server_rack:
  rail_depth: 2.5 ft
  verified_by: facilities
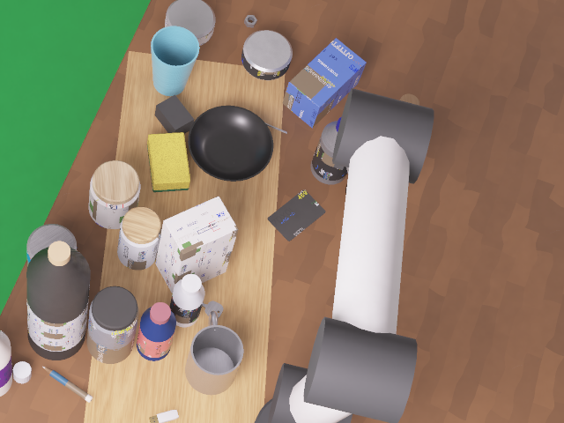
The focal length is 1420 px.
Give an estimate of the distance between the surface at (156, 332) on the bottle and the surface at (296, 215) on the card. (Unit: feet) 1.2 ft.
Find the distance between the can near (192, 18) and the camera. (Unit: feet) 8 ft.
